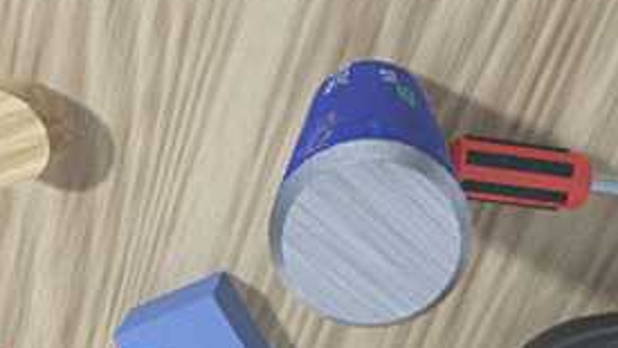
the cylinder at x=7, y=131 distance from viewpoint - 284 millimeters
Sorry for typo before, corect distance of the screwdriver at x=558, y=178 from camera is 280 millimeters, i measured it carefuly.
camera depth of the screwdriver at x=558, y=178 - 280 millimeters
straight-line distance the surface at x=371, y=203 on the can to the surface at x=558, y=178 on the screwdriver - 143 millimeters
